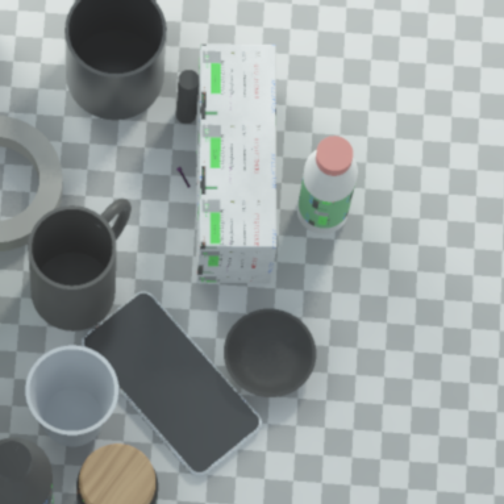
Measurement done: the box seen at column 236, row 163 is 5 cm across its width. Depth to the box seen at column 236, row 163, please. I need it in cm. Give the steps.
Physical size ≈ 5.0 cm (given)
Edge pixels: (198, 163), (275, 163)
Size in pixels = 275 - 198 = 77 px
Focal length ≈ 3020 px
Depth = focal length · physical size / size in pixels = 3020 · 5.0 / 77 = 196.1 cm
